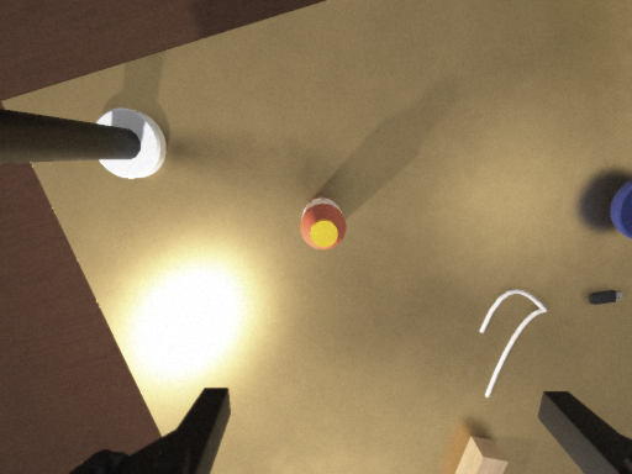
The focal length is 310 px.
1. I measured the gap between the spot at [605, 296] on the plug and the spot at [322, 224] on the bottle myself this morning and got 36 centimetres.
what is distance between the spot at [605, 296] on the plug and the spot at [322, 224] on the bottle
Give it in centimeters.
36 centimetres, going by the figure you gave.
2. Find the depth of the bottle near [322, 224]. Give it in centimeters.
The depth is 25.4 centimetres.
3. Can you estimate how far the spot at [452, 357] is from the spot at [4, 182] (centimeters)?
112.5 centimetres
